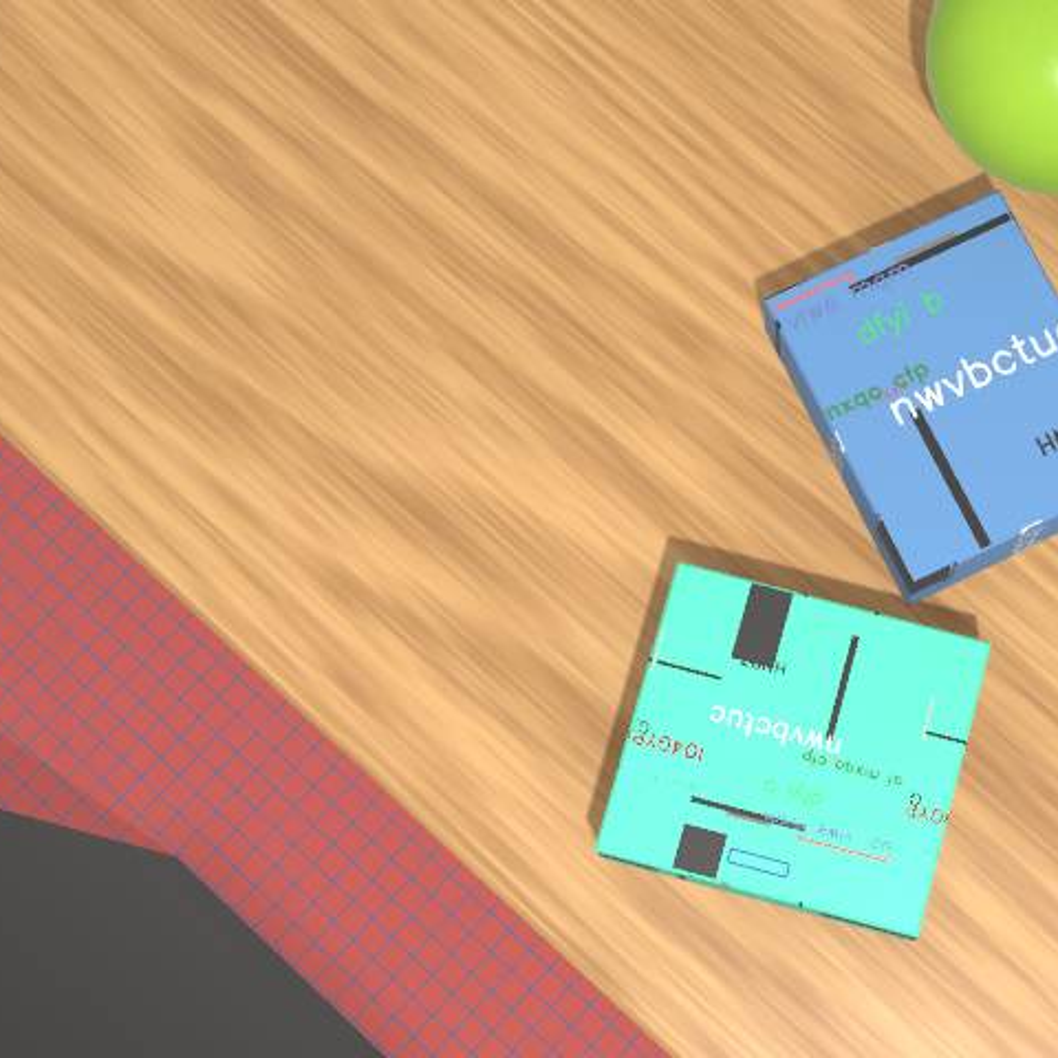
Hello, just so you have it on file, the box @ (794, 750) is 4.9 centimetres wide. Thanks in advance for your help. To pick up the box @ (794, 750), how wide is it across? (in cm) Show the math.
Real size = 4.9 cm, as given
Answer: 4.9 cm
